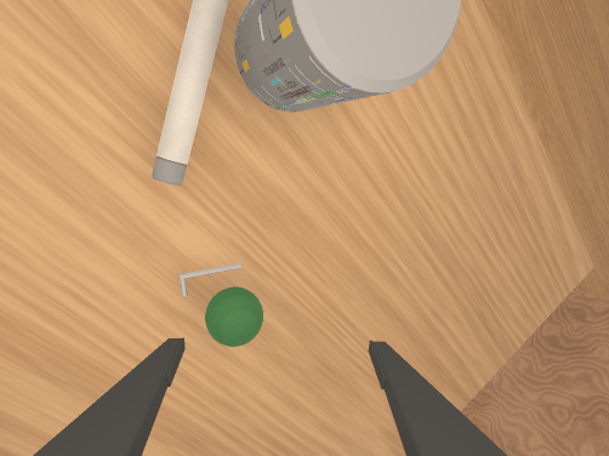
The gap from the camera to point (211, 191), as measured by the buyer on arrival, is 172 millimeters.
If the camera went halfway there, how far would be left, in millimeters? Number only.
86

